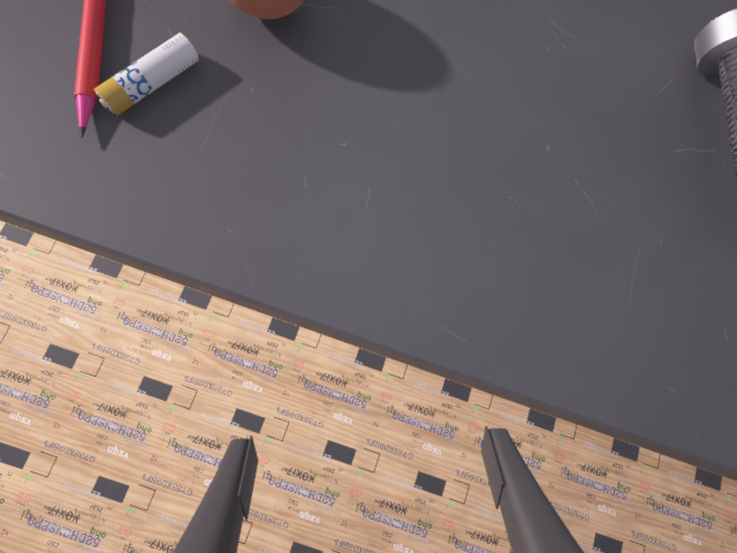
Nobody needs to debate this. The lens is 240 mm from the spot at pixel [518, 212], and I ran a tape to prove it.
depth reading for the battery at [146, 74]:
220 mm
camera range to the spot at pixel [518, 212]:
240 mm
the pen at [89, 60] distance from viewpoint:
223 mm
